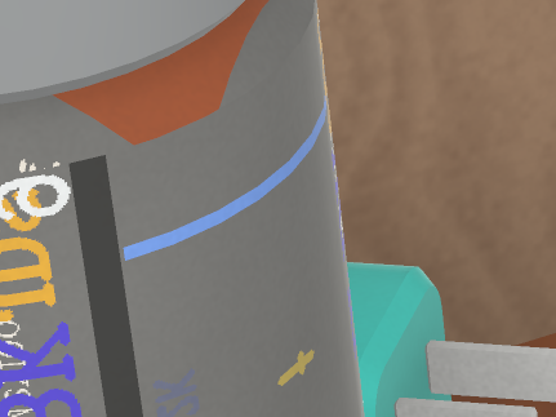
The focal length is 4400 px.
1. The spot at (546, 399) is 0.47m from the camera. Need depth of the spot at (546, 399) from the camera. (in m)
0.47m
